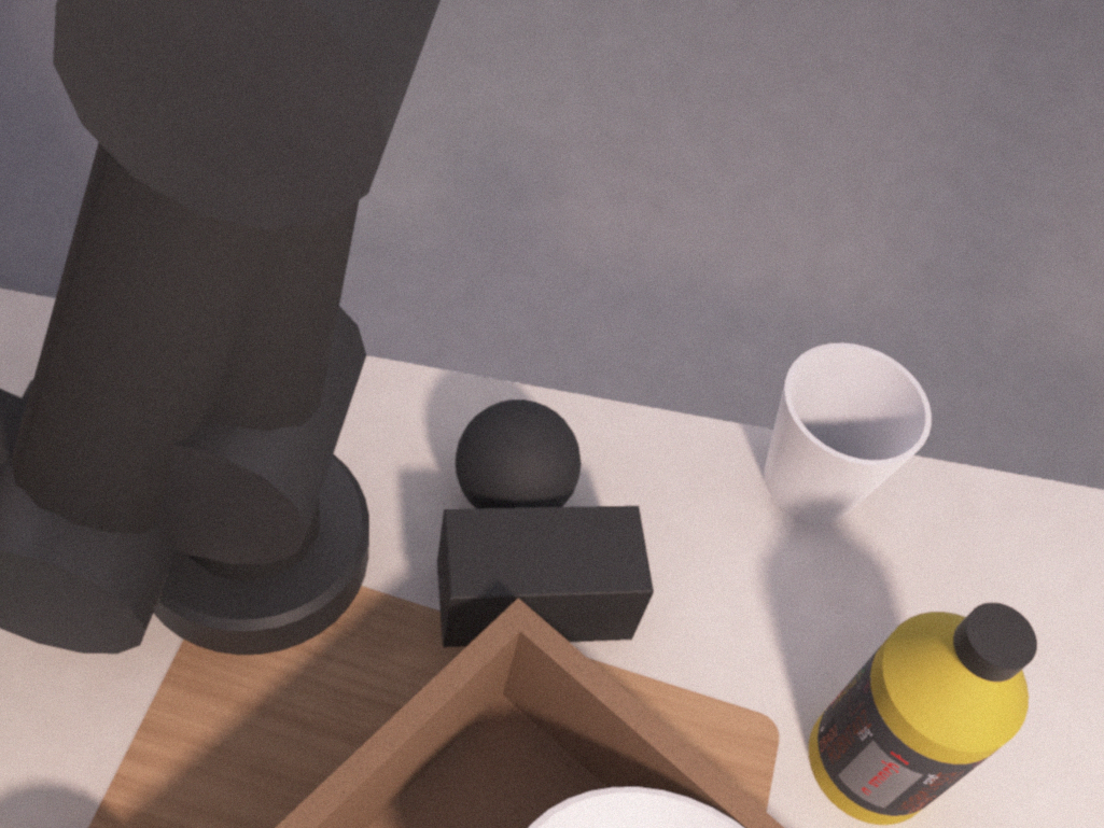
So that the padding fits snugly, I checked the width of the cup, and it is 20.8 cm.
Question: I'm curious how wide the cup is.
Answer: 20.8 cm

